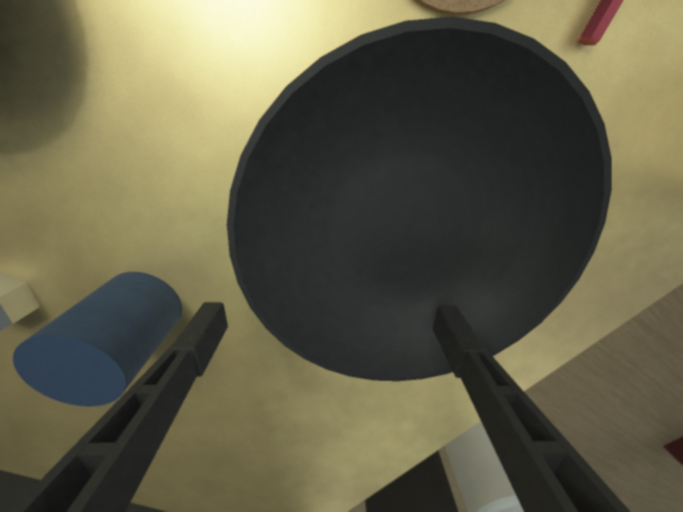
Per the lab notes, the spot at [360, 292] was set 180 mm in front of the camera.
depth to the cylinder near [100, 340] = 128 mm
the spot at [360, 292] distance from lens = 180 mm
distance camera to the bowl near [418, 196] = 154 mm
